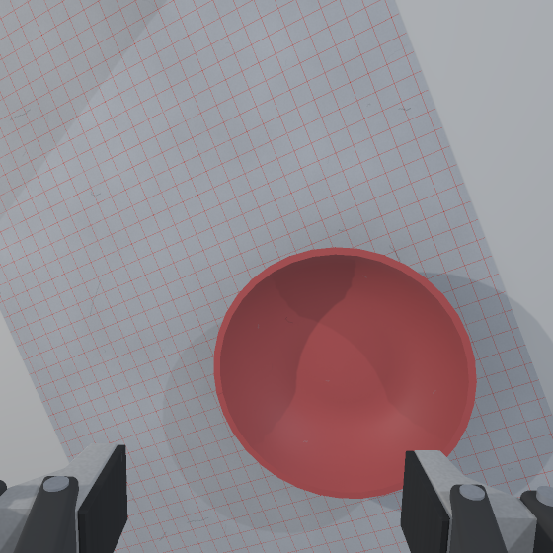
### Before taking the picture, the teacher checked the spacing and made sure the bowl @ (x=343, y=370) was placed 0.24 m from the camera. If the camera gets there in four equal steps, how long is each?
Going by the figure you gave, it's 0.06 m.

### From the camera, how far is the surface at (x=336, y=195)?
Depth: 0.232 m.

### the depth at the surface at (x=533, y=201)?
Depth: 0.216 m.

